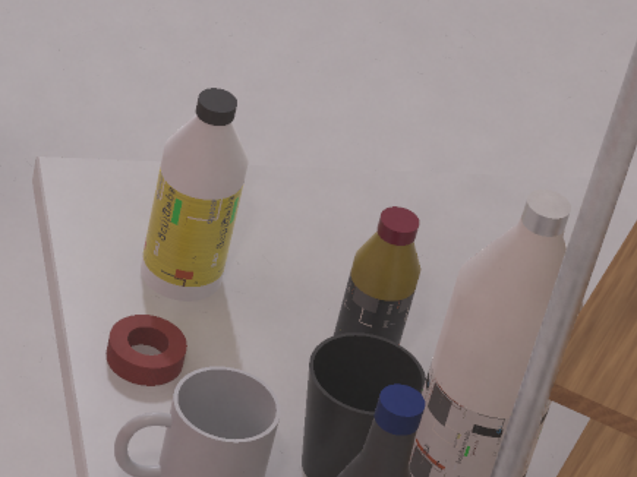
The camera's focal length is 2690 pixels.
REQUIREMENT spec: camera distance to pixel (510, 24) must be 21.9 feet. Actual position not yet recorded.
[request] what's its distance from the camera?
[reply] ~12.6 feet
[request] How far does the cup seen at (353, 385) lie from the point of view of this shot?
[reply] ~6.6 feet
